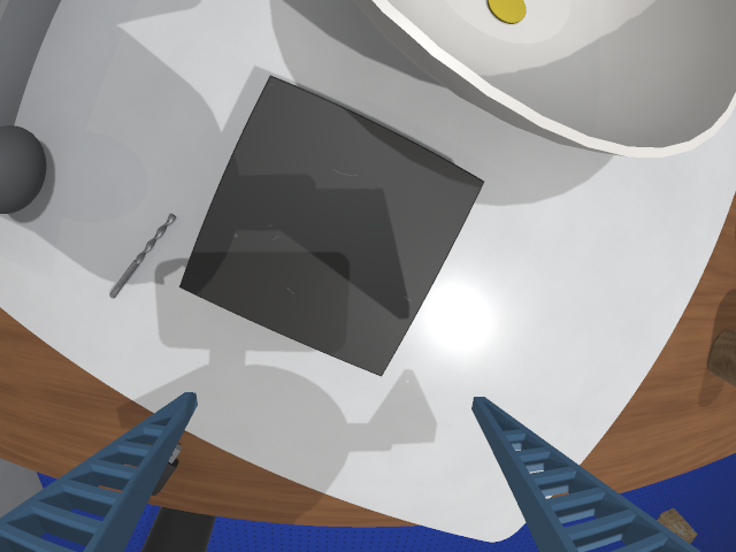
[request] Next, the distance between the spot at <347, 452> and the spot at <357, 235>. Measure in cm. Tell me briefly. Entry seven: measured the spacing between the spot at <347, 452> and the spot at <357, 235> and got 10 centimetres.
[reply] I get 10 centimetres.
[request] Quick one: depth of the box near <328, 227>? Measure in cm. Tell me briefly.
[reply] It's 12.2 centimetres away.
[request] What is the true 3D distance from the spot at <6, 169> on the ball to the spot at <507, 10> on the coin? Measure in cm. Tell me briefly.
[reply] It comes to 19.3 centimetres.
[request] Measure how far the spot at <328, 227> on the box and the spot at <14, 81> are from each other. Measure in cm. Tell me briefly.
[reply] It comes to 14.9 centimetres.
